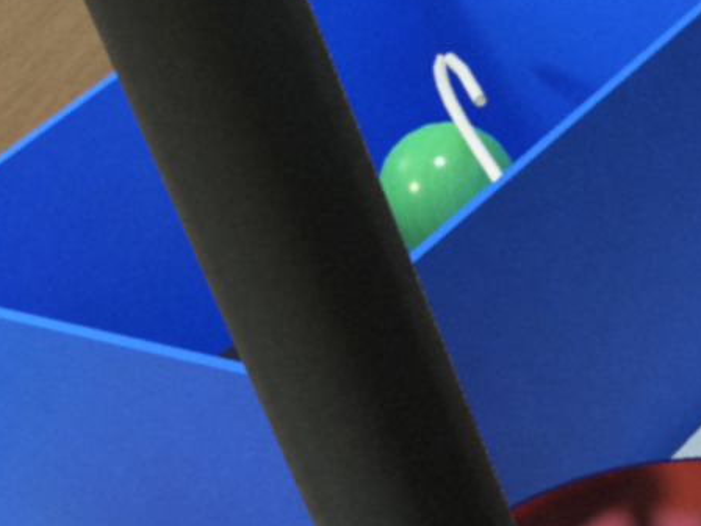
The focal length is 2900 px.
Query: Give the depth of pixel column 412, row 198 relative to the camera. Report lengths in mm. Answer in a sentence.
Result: It's roughly 1341 millimeters from the lens.
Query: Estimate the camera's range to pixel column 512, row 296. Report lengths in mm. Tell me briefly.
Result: Maybe 1152 millimeters.
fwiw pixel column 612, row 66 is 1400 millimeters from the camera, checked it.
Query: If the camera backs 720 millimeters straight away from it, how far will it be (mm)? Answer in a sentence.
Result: It works out to 2120 millimeters.
